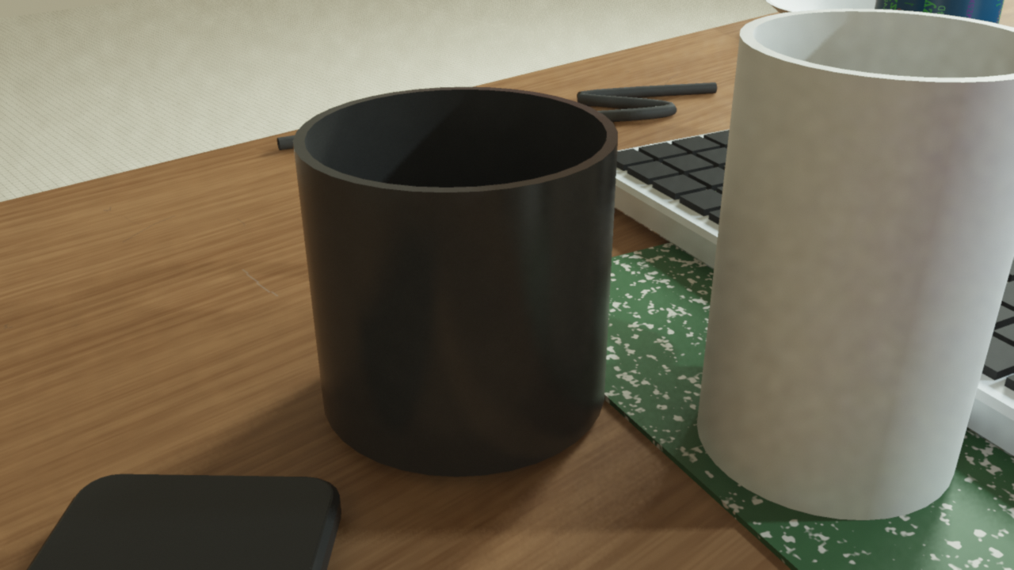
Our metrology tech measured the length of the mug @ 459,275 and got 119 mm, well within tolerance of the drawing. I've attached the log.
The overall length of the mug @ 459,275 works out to 119 mm.
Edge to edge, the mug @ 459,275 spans 81 mm.
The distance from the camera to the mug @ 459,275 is 226 mm.
